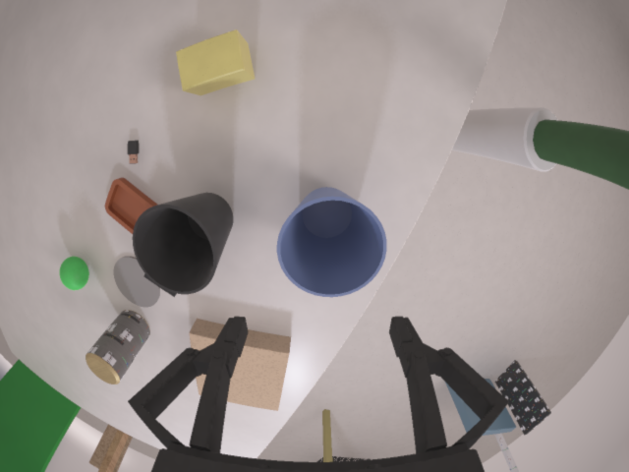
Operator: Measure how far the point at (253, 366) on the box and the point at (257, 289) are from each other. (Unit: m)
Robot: 0.124 m
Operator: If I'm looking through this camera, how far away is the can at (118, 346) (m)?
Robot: 0.305 m
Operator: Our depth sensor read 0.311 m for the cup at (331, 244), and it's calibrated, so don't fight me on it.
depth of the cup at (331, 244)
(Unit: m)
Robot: 0.311 m
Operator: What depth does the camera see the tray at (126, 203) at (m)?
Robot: 0.307 m
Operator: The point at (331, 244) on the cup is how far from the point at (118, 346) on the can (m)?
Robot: 0.348 m
